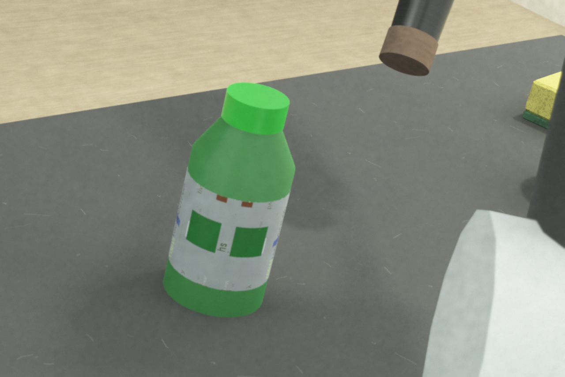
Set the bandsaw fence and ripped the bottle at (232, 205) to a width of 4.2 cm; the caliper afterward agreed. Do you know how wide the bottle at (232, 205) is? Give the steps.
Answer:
True span = 4.2 cm (from the question)
Answer: 4.2 cm
